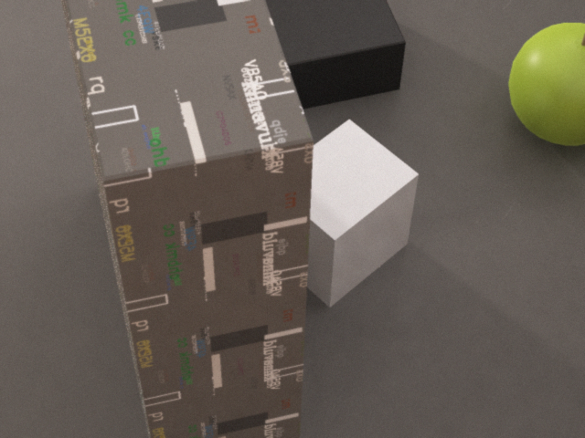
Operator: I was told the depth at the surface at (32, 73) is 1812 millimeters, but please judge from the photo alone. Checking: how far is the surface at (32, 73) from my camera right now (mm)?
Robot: 711 millimeters
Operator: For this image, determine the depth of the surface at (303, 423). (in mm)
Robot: 581 millimeters
